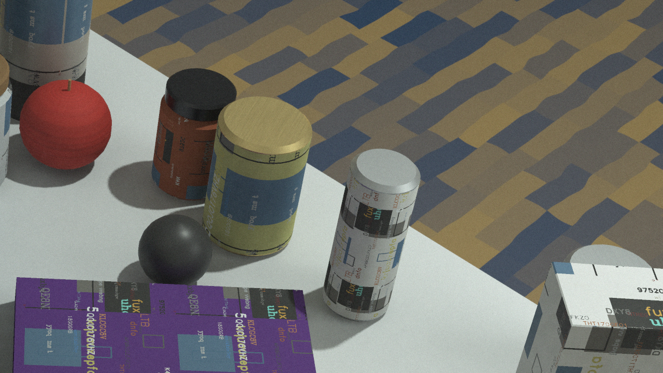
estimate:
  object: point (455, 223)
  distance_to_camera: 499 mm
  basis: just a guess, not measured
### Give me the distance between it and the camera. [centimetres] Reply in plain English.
The depth of point (455, 223) is 262.7 cm.

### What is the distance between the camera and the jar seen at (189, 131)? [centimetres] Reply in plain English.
The depth of the jar seen at (189, 131) is 135.3 cm.

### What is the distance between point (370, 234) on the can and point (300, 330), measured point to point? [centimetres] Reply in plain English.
The segment joining point (370, 234) on the can and point (300, 330) has a length of 8.9 cm.

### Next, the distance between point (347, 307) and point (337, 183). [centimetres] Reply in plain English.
Straight-line distance, point (347, 307) to point (337, 183): 17.6 cm.

